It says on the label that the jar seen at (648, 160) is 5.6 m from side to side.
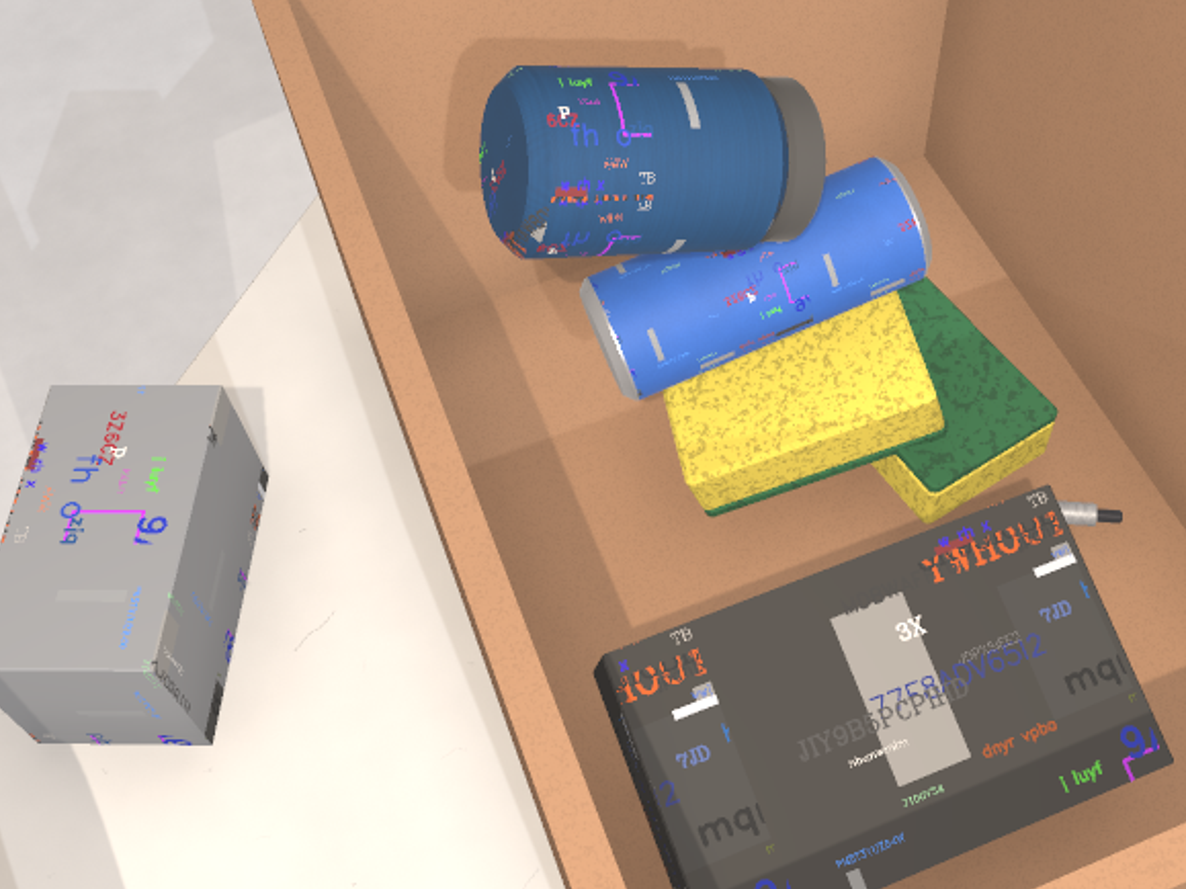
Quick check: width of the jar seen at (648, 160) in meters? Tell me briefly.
About 0.063 m, going by the photo. Is 5.6 m a typo?
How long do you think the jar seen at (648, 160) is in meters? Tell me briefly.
Looks like 0.121 m.
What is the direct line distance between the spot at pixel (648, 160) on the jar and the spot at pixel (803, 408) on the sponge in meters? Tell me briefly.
Around 0.143 m.
